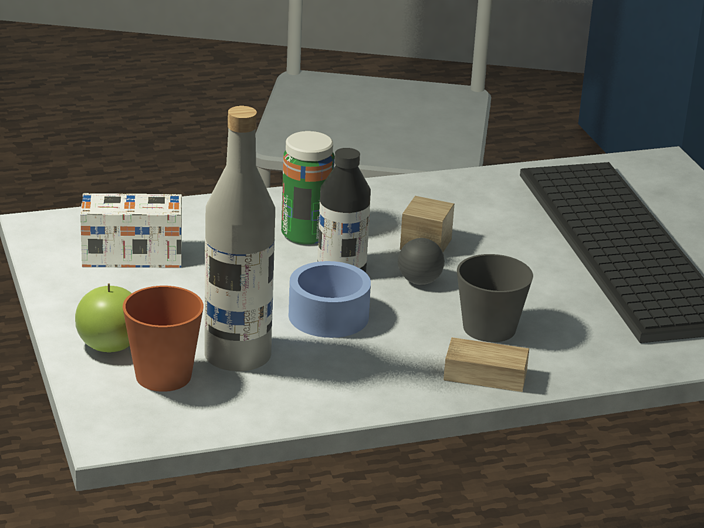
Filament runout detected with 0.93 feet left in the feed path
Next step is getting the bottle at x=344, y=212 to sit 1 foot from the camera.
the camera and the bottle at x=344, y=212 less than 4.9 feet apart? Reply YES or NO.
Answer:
NO
